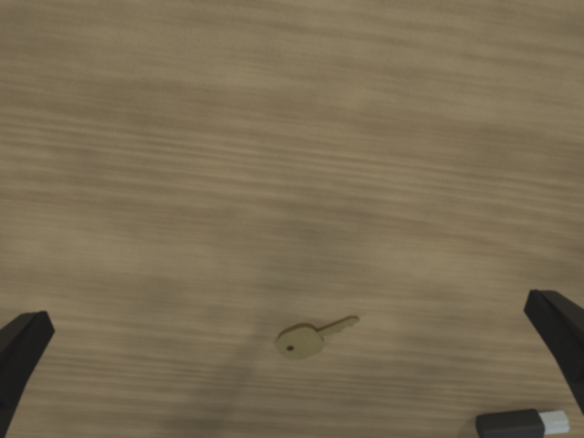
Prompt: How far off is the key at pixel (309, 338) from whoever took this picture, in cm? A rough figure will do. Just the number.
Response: 24

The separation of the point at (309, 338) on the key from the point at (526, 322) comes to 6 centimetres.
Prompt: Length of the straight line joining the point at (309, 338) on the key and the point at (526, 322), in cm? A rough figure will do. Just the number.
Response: 6

